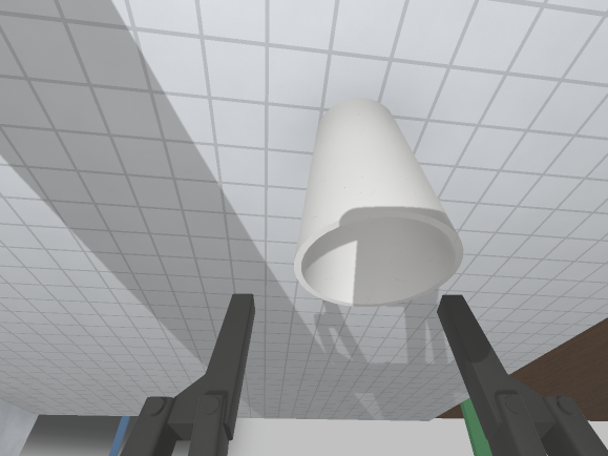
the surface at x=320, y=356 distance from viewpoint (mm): 488
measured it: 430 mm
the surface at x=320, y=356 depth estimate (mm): 430
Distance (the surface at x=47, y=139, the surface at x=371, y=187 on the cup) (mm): 182
